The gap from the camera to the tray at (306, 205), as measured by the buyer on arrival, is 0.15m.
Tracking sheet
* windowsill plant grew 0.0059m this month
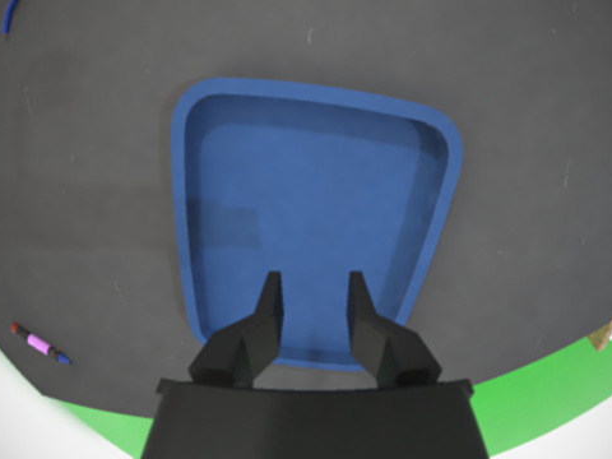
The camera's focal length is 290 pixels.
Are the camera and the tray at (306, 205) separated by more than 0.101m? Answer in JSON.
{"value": true}
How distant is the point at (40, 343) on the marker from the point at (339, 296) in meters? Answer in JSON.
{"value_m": 0.378}
